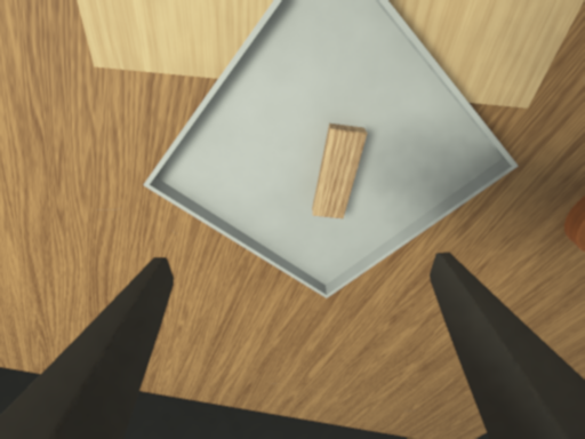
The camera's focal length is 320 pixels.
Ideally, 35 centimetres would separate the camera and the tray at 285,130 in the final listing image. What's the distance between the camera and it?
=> 28.2 centimetres.
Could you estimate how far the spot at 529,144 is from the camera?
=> 29.5 centimetres.
